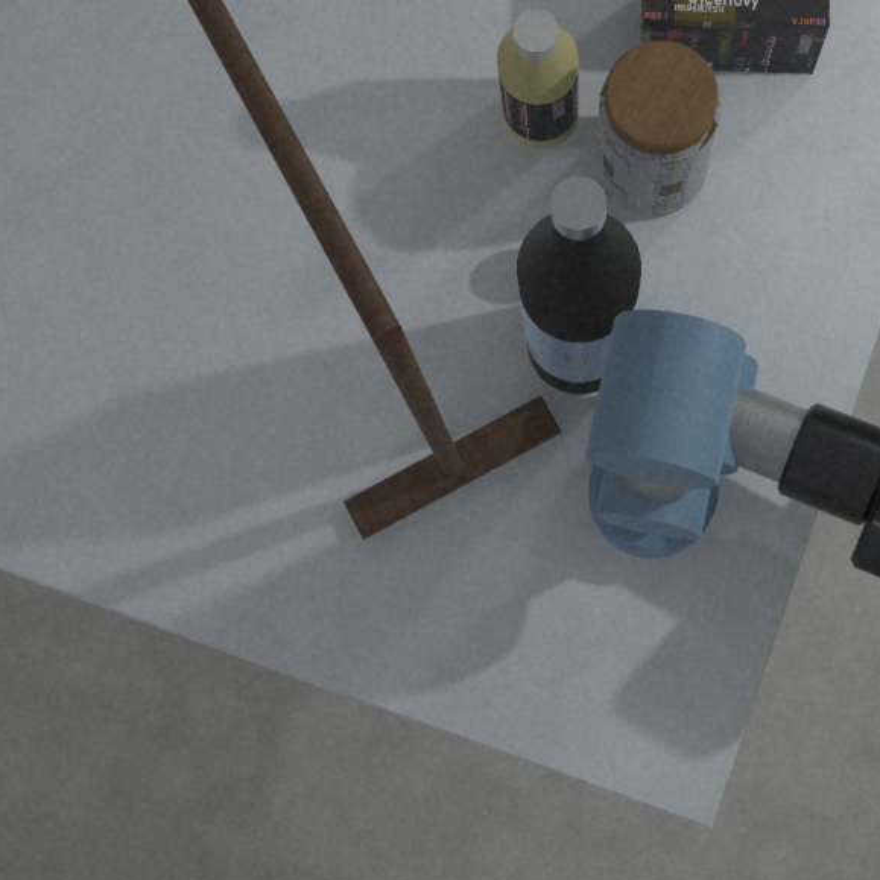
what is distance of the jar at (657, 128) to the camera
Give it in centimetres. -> 100.2 cm.
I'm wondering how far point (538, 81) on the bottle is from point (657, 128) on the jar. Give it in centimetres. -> 9.3 cm.
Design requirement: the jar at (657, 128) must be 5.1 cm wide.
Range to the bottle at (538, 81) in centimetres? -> 103.4 cm.
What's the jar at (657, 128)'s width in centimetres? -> 7.8 cm.
